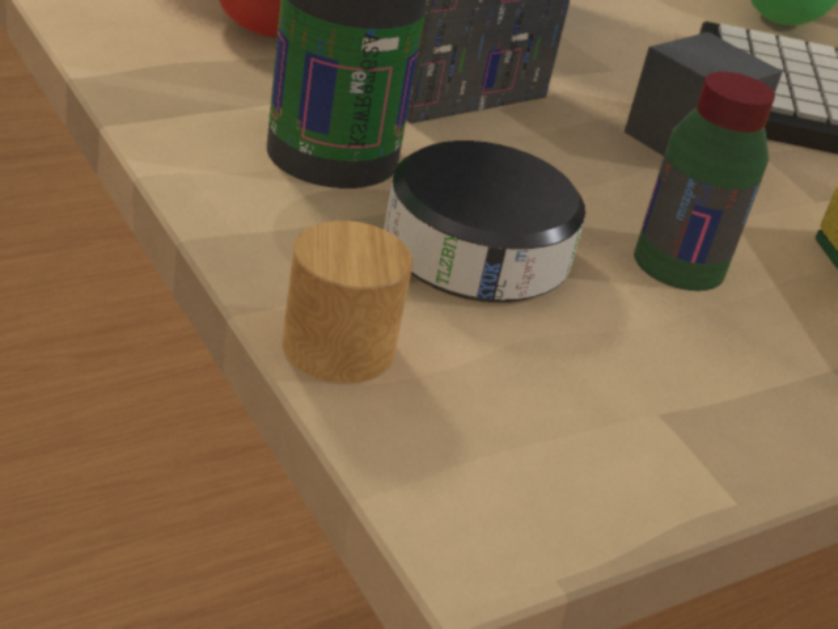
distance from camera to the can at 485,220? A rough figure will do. 0.51 m.
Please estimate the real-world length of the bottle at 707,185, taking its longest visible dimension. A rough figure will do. 0.1 m.
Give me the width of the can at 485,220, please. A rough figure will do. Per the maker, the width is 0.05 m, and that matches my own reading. 0.05 m.
